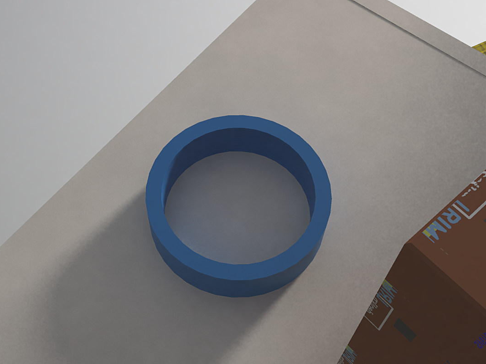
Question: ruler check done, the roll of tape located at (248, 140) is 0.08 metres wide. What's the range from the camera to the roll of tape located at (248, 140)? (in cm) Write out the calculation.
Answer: Physical size ≈ 8.0 cm (your figure)
Edges: (146, 206), (330, 206)
Apparent size = 330 − 146 = 184 px
Focal length ≈ 730 px
Distance = focal length × physical size ÷ apparent size = 730 × 8.0 ÷ 184 = 31.7 cm
